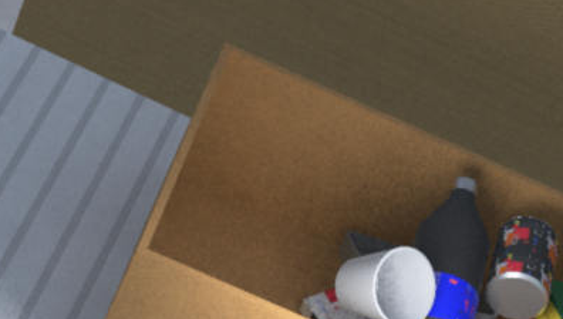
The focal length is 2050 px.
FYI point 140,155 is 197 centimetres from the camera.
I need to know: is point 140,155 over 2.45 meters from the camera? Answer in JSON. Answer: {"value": false}
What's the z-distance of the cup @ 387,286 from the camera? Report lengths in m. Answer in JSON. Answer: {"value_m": 1.76}
